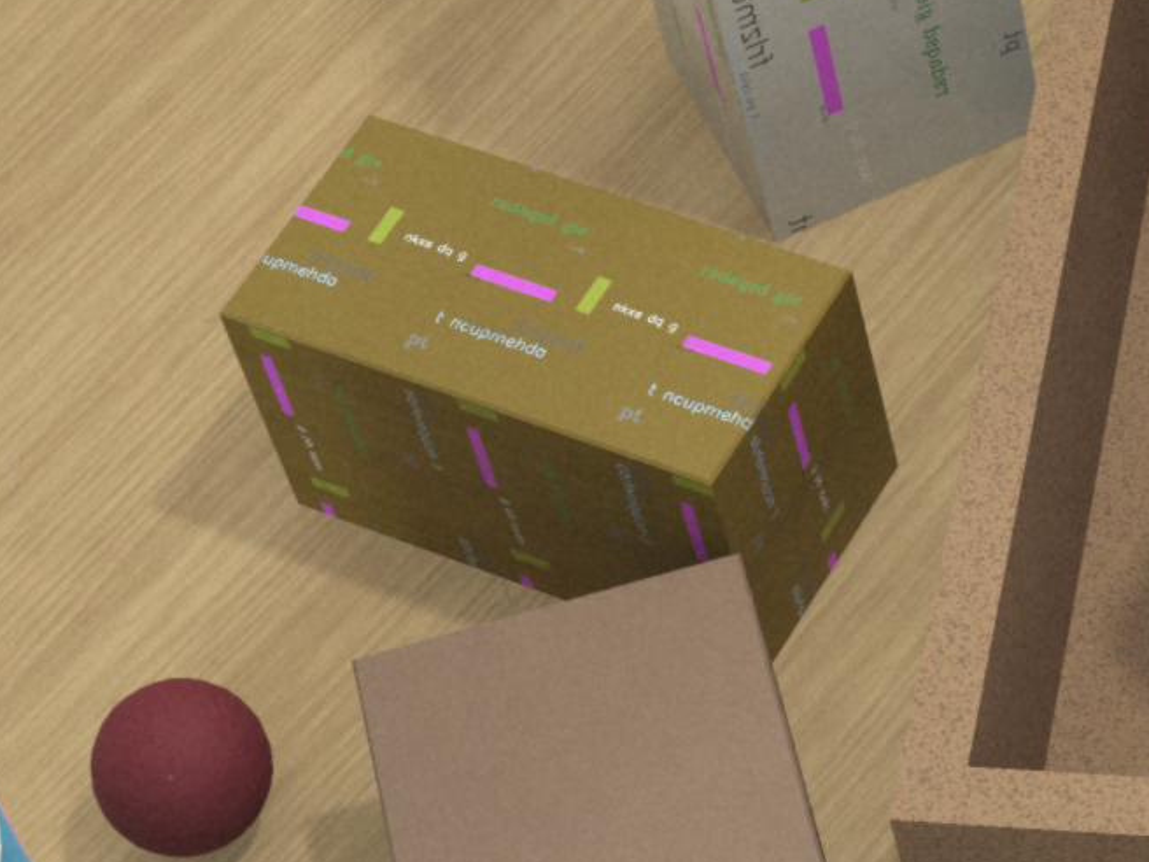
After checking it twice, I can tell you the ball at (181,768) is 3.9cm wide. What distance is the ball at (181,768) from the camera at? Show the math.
True size = 3.9 cm (from the question)
Edge pixels: (99, 734), (265, 801)
Apparent size = √((265 − 99)² + (801 − 734)²) = 179 px
Focal length ≈ 4550 px
Depth = focal length × true size ÷ apparent size = 4550 × 3.9 ÷ 179 = 99.1 cm
